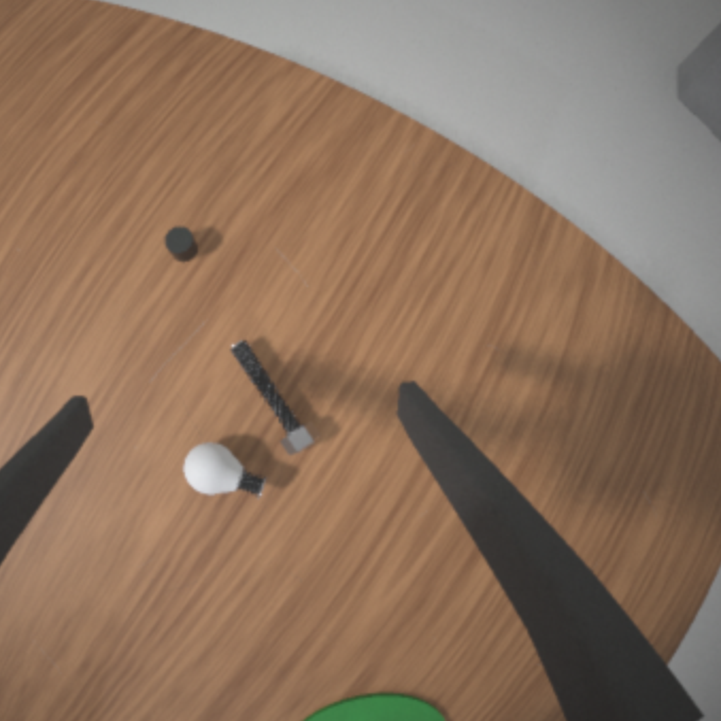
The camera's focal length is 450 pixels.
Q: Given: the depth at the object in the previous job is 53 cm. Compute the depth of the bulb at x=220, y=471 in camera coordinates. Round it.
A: about 19 cm
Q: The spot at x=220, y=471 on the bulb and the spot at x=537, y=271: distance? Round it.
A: about 21 cm
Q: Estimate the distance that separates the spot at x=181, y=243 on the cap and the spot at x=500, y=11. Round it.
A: about 169 cm
